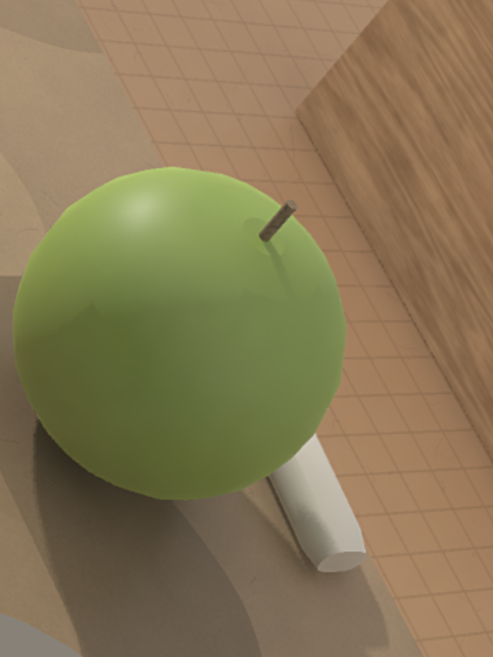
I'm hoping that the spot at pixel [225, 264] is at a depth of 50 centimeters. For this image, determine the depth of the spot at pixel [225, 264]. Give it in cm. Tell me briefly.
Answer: Maybe 53.4 centimetres.
